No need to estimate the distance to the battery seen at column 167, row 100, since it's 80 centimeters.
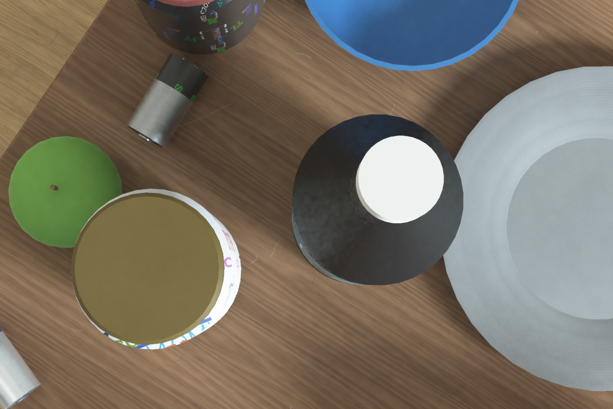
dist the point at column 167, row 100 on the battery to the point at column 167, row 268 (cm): 17
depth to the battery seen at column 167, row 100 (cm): 80
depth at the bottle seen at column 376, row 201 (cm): 49
